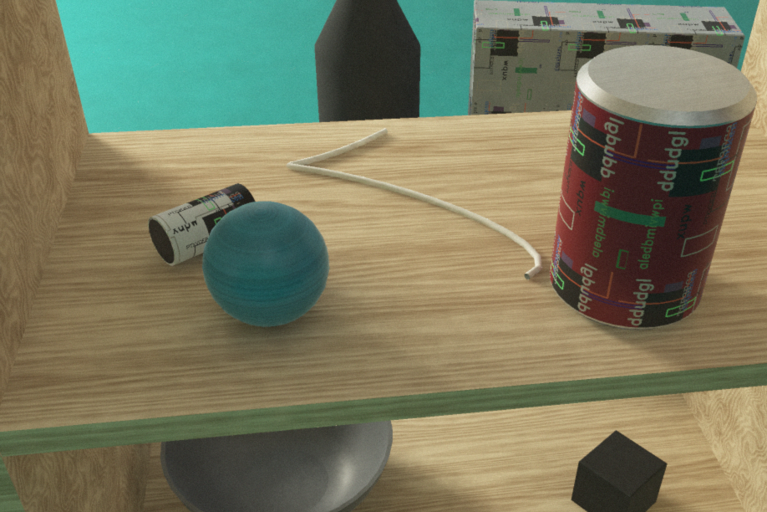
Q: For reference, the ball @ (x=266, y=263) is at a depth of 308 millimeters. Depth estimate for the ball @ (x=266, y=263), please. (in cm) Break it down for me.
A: Distance = 30.8 cm (as stated)
Answer: 30.8 cm
